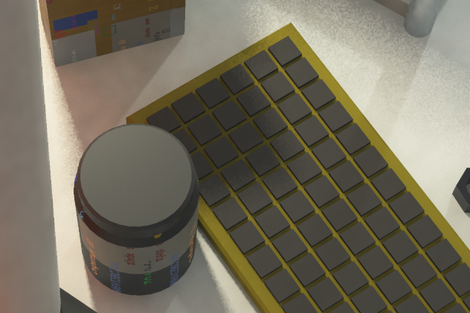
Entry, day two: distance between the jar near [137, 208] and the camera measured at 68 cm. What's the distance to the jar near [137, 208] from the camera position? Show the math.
Depth = 68.0 cm, as given
There's nothing to calculate: the depth is 68.0 cm.
